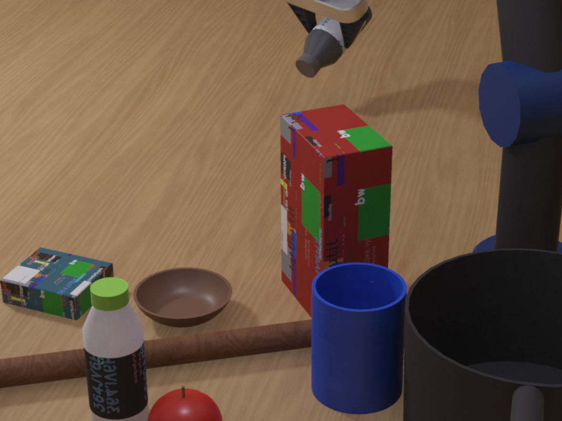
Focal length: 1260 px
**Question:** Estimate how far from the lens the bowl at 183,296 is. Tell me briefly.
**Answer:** Estimated at 121.2 centimeters.

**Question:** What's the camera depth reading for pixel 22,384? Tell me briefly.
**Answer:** About 108.5 centimeters.

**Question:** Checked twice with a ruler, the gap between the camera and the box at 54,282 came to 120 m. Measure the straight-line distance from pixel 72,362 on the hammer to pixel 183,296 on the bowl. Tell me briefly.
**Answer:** Close to 16.1 centimeters.

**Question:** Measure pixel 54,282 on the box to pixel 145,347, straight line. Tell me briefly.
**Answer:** 14.5 centimeters

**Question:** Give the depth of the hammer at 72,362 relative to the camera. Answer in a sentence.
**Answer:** It's about 108.5 centimeters away.

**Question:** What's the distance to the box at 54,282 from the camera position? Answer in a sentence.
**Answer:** It looks closer to 119.5 centimeters, so I'd double-check that 120 m.

